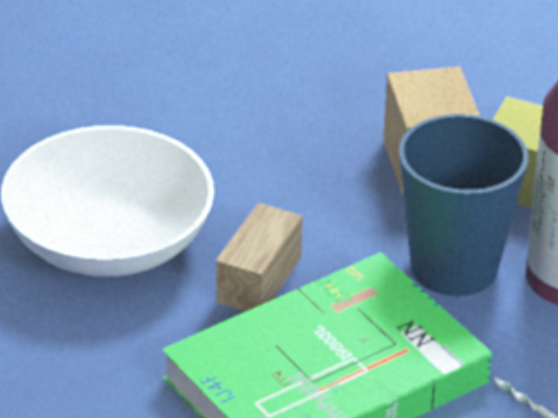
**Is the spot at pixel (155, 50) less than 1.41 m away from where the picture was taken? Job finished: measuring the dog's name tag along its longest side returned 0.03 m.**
Nope.

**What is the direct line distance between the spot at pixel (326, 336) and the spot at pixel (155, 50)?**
~0.37 m.

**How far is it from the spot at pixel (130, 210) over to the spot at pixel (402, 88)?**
~0.21 m.

